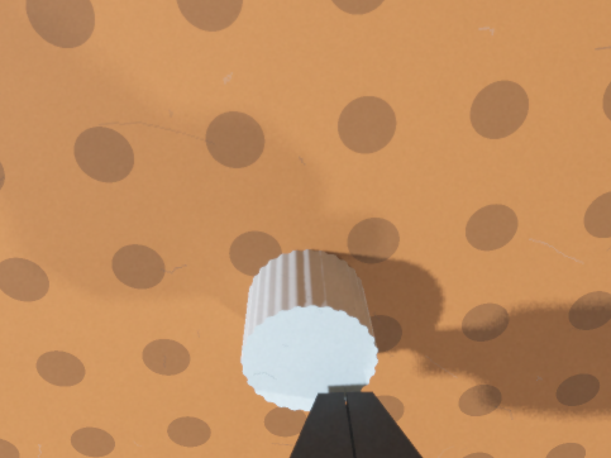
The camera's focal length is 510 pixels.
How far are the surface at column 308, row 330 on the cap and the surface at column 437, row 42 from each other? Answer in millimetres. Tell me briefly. Approximately 74 mm.
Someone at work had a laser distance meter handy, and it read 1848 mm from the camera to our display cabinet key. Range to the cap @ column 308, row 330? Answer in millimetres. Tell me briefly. 122 mm from the camera.
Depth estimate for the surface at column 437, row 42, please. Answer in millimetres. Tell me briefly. 118 mm or so.
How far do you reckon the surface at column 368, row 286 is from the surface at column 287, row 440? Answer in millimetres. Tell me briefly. About 68 mm apart.
